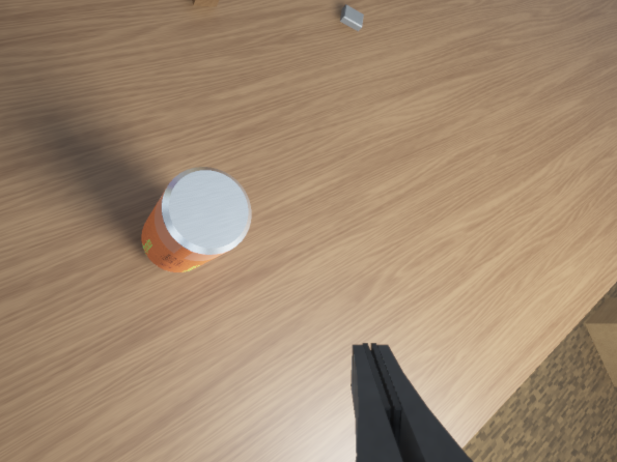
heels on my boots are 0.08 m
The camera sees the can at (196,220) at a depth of 0.3 m.
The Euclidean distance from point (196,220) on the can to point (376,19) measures 0.46 m.
